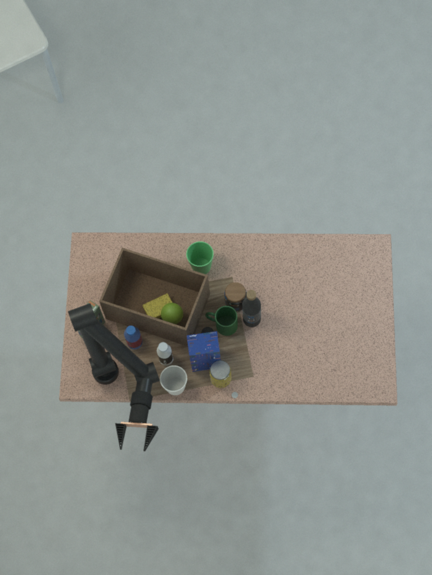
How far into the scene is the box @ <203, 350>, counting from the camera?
about 3.47 meters
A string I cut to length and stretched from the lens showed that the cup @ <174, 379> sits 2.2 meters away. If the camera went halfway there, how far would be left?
1.1 meters
